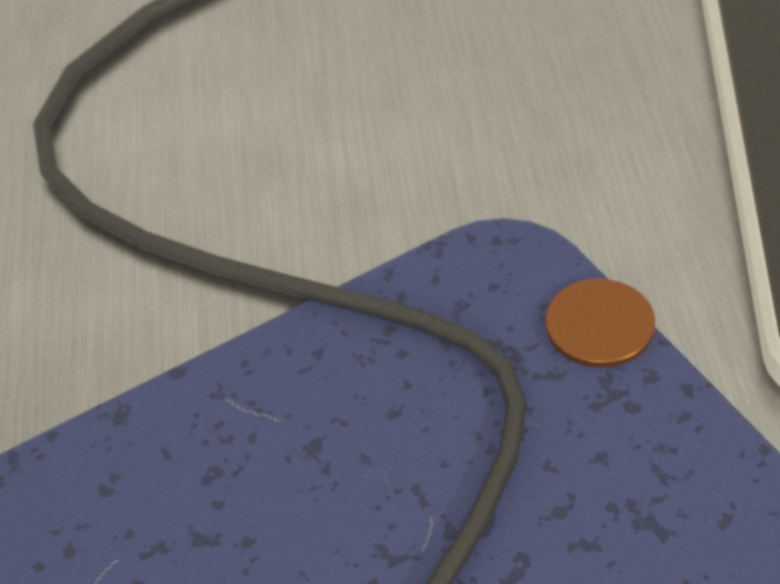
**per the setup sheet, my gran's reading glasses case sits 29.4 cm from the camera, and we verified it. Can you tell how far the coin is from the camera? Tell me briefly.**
About 27 cm.

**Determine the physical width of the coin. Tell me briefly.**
Around 2 cm across.

